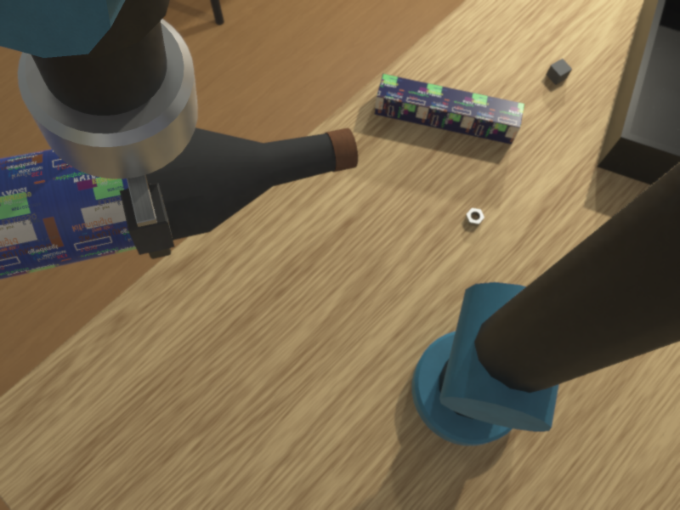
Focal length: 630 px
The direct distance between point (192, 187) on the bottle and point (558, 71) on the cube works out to 63.2 cm.
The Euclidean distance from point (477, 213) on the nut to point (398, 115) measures 17 cm.
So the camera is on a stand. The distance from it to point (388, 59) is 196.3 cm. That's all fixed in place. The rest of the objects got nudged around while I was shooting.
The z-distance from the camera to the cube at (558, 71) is 85.9 cm.
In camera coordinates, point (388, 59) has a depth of 196.3 cm.
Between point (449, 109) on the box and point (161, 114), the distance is 57.2 cm.
